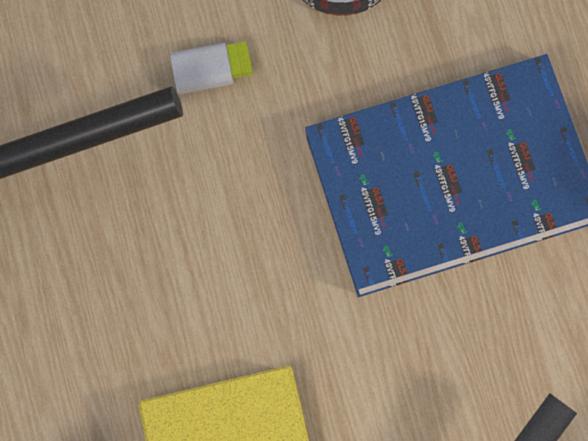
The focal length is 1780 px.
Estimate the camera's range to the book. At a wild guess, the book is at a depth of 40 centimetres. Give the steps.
Real size ≈ 12.4 cm
Opposite edges: (429, 89), (481, 258)
Apparent size = √((481 - 429)² + (258 - 89)²) = 177 px
Distance = focal length × real size / apparent size = 1780 × 12.4 / 177 = 124.7 cm
